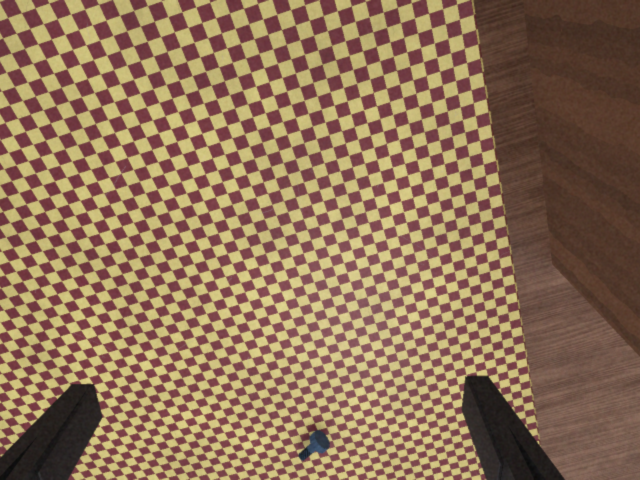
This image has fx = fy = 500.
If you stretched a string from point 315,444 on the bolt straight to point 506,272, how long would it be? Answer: About 223 mm.
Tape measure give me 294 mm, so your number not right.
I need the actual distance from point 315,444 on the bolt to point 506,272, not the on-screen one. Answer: 294 mm, going by the figure you gave.
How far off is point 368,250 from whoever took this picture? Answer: The camera is 499 mm from point 368,250.
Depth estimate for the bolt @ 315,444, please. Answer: The camera is 585 mm from the bolt @ 315,444.
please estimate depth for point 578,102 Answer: That's 1109 mm.
